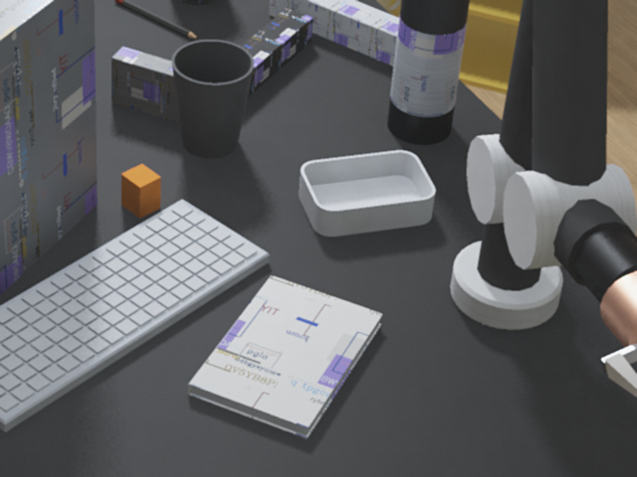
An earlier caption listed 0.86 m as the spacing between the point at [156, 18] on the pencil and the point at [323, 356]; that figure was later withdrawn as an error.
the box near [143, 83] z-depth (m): 1.97
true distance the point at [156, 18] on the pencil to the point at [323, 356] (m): 0.65
